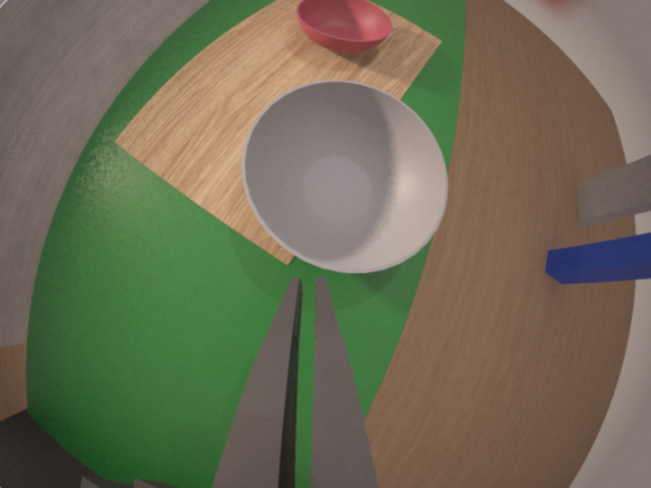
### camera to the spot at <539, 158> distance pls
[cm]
148.3 centimetres

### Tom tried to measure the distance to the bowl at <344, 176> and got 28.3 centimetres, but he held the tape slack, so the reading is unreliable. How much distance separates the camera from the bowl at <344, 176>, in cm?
29 centimetres

